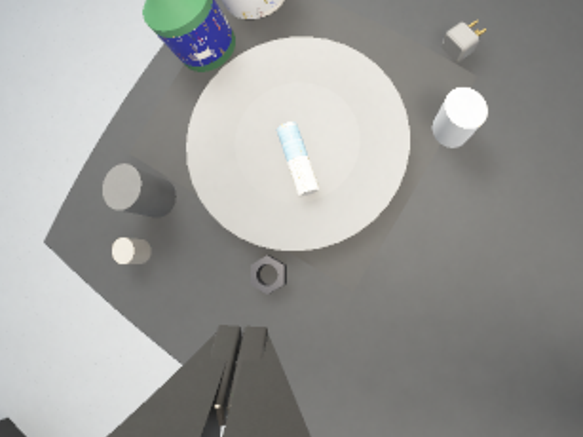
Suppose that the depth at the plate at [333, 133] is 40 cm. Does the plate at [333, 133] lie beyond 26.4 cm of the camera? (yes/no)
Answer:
yes
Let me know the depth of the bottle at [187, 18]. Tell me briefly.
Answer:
33.4 cm from the camera.
